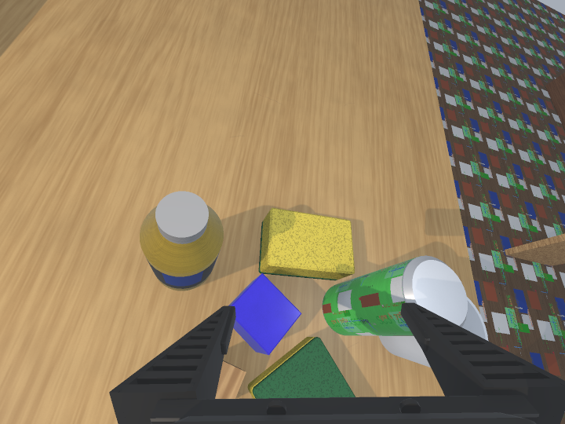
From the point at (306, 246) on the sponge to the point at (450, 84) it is 248 cm.
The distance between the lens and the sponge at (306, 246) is 27 cm.
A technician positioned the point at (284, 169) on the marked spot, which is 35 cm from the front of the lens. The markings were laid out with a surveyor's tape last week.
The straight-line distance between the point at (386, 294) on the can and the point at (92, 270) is 25 cm.
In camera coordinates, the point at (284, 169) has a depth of 35 cm.
